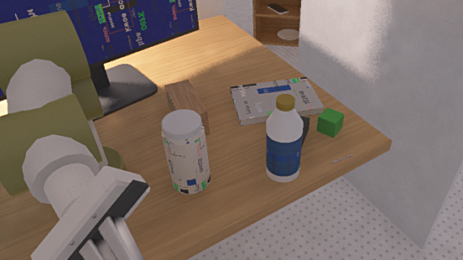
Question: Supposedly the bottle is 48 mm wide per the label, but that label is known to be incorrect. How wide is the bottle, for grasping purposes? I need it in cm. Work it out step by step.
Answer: Depth ≈ 62.1 cm
Edge pixels: (266, 137), (301, 137)
Size in the image = 301 - 266 = 35 px
Focal length ≈ 380 px
True size = depth * size in the image / focal length = 62.1 * 35 / 380 = 5.7 cm
